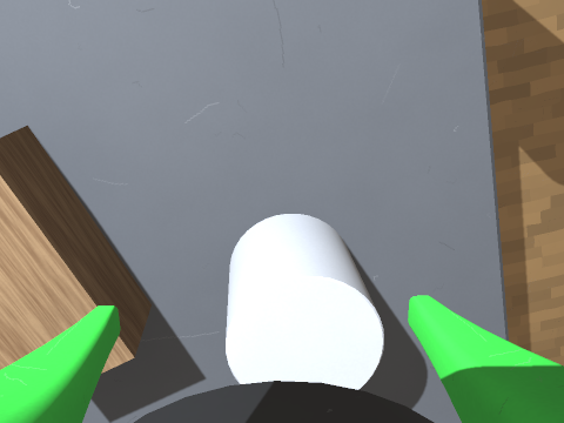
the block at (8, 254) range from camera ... 6 inches
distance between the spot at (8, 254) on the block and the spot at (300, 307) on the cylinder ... 3 inches
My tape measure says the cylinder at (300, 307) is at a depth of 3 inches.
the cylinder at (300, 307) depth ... 3 inches
